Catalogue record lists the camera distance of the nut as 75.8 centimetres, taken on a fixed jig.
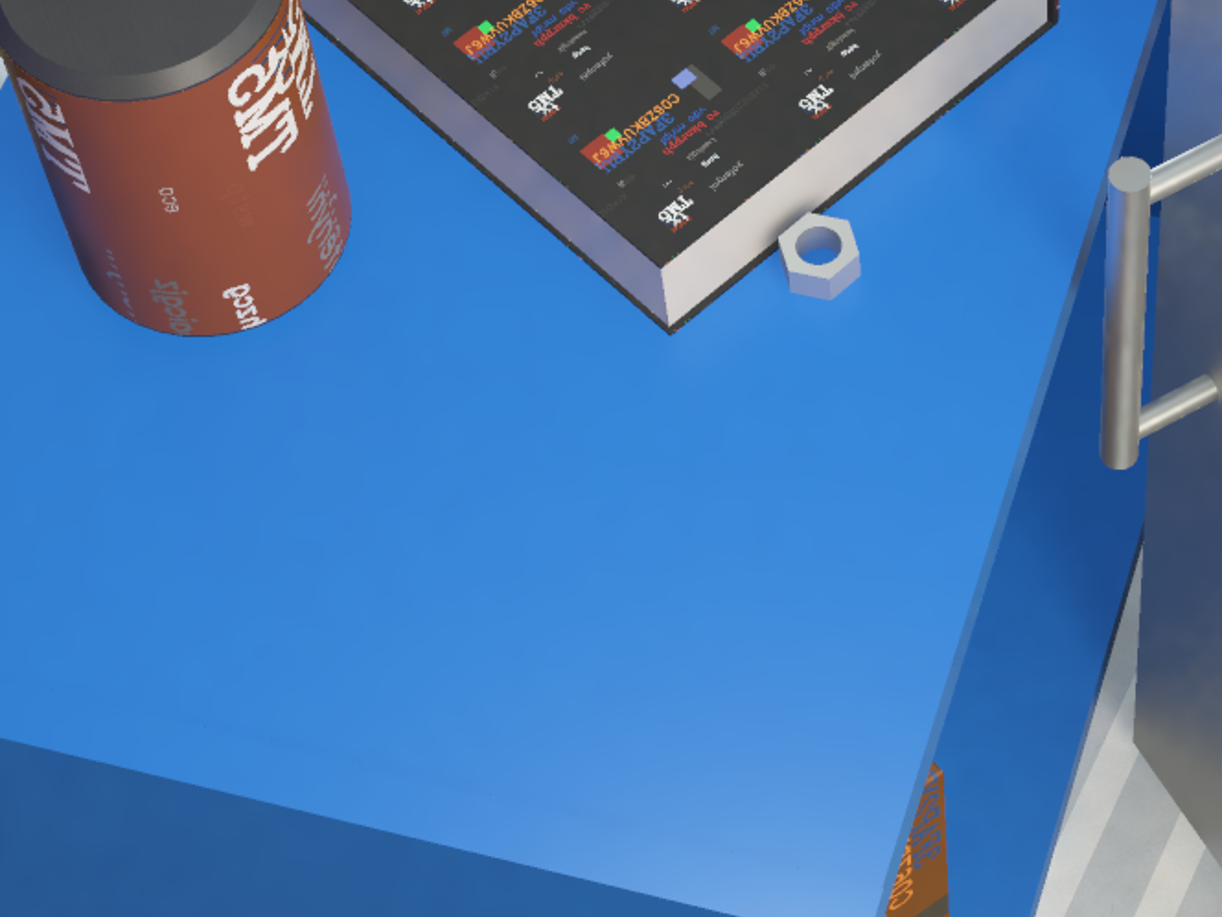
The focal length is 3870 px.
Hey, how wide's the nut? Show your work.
Distance from the camera = 75.8 cm (from the question)
Endpoints: (782, 267), (854, 245)
Size in pixels = √((854 - 782)² + (267 - 245)²) = 75 px
Physical size = distance from the camera · size in pixels / focal length = 75.8 · 75 / 3870 = 1.5 cm
